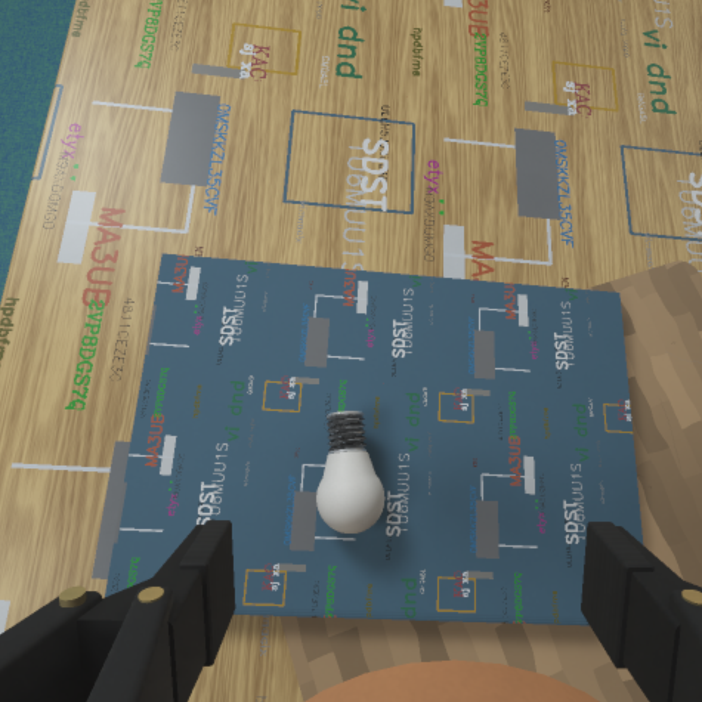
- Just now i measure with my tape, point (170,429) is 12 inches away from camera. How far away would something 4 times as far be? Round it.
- It works out to 48 inches.
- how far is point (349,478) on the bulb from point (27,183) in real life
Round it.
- I get 69 inches.
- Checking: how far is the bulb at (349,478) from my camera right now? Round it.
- It's 11 inches away.
